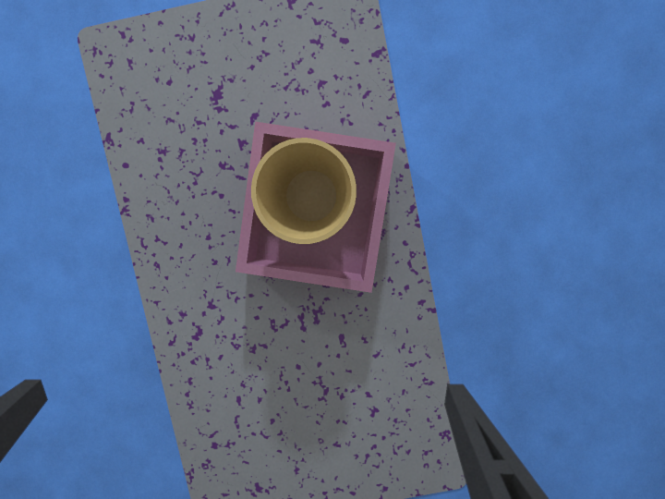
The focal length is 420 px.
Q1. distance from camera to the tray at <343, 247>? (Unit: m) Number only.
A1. 0.344

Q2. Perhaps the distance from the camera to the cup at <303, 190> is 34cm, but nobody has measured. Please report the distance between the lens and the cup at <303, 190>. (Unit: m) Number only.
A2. 0.337

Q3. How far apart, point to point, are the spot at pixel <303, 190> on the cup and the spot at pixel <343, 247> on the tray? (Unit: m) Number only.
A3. 0.056

